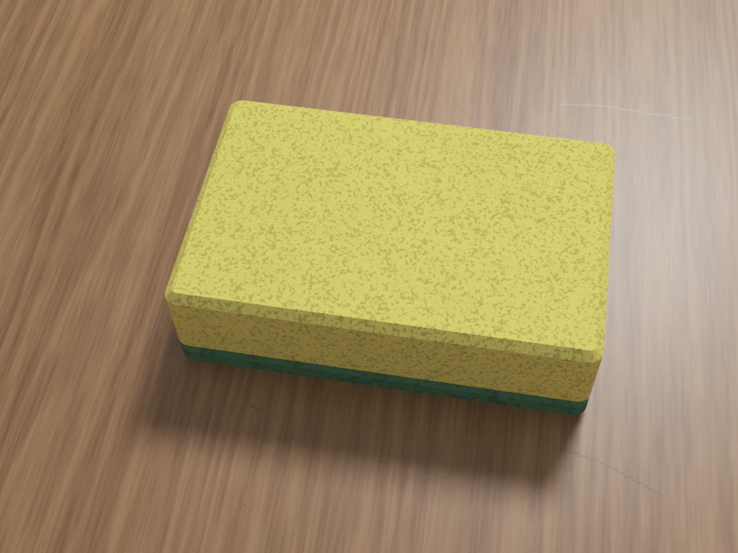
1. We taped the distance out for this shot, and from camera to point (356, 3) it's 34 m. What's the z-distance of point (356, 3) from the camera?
34 m can't be right. It looks like about 34 centimeters.
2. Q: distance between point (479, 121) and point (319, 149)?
About 6.4 centimeters
